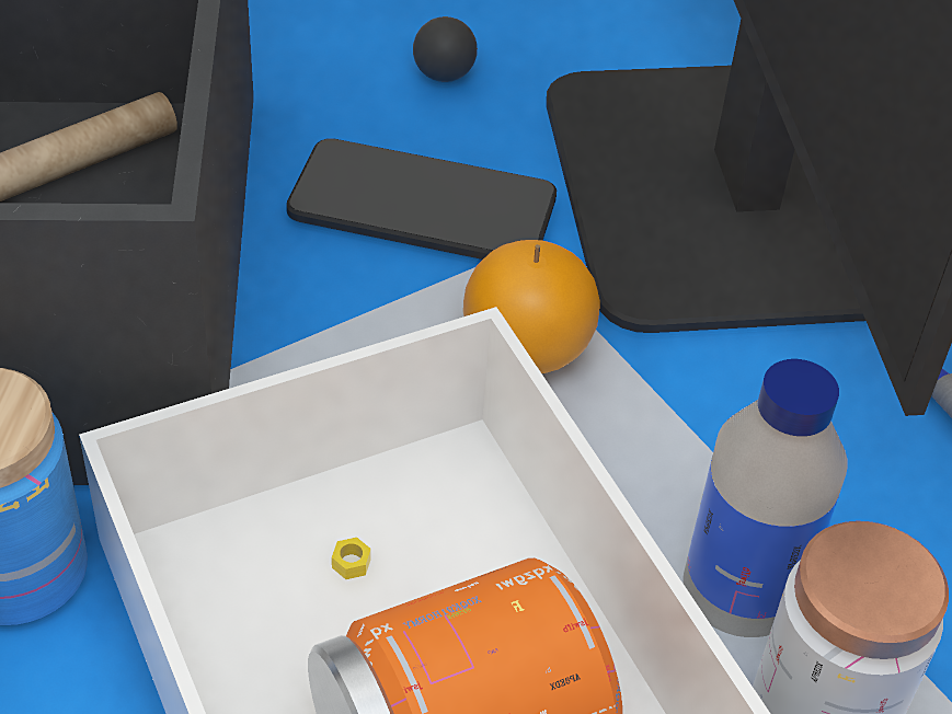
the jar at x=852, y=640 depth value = 600 mm.
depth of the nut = 734 mm.
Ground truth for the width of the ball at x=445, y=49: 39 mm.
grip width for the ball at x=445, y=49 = 39 mm.
